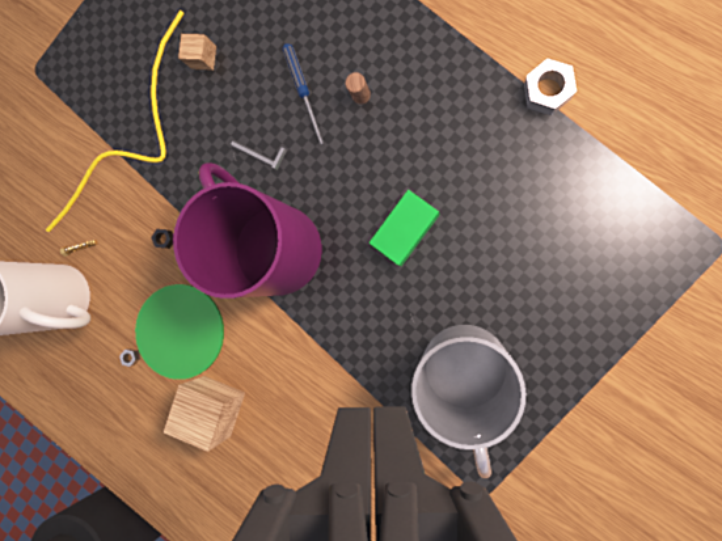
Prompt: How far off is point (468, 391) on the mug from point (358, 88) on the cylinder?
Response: 11.7 inches

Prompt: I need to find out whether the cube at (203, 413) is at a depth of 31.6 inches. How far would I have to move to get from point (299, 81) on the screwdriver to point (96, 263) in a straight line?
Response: 11.5 inches

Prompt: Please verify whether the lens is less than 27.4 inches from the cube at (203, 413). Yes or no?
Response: yes

